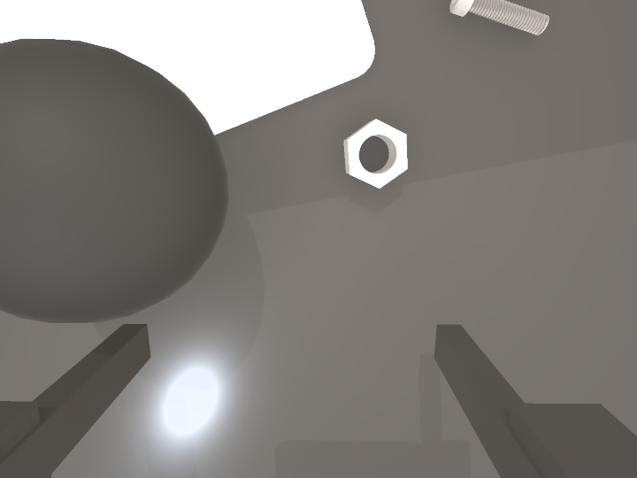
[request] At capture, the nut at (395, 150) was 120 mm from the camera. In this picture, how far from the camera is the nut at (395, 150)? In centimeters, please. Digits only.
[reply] 12
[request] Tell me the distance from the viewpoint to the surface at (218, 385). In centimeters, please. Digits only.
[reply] 14.6
